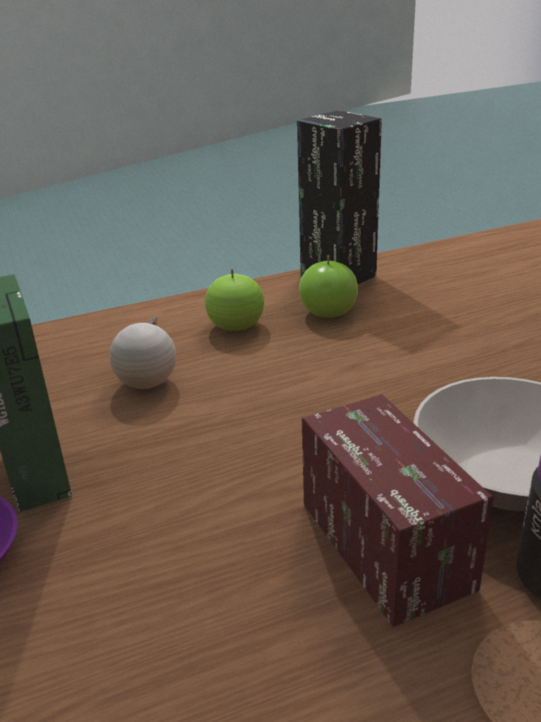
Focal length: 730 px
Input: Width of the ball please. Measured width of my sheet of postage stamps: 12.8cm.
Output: 6.3cm.
